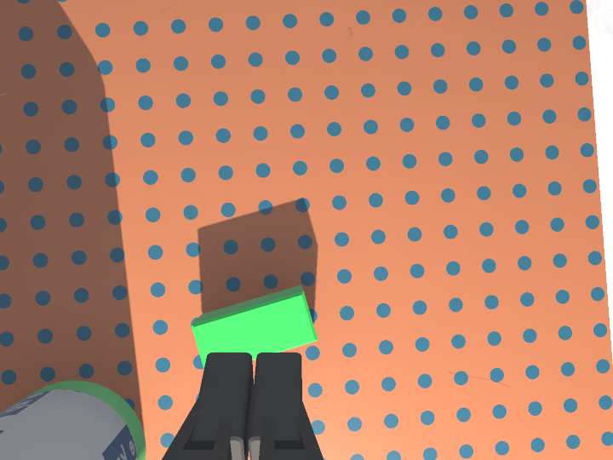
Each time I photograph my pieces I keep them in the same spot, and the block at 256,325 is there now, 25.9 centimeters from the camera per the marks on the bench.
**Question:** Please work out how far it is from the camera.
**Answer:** 25.9 centimeters

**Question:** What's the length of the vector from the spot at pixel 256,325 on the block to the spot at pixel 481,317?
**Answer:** 13.2 centimeters

